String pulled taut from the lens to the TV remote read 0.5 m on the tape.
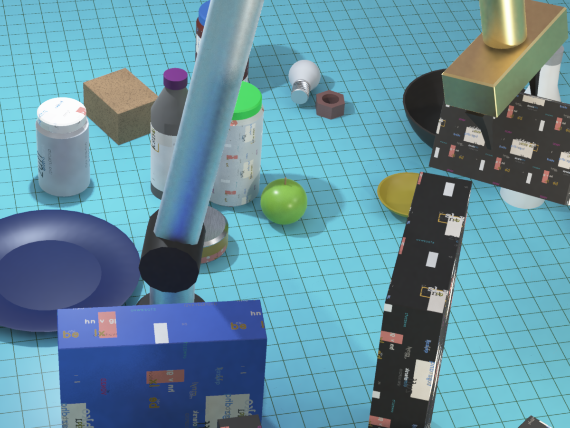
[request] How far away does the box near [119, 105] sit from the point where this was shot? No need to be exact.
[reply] 2 m
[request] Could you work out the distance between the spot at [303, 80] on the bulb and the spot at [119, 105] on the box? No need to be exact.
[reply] 0.3 m
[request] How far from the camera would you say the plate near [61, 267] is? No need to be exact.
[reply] 1.8 m
